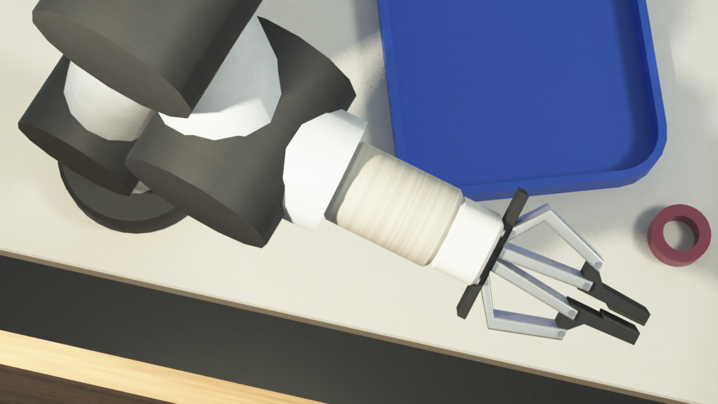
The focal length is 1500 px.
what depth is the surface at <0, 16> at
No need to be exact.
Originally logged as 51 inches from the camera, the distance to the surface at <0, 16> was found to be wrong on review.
Seen from the camera, the surface at <0, 16> lies at a depth of 54 inches.
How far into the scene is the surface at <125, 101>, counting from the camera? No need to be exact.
The depth of the surface at <125, 101> is 39 inches.
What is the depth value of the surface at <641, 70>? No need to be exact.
The camera sees the surface at <641, 70> at a depth of 54 inches.
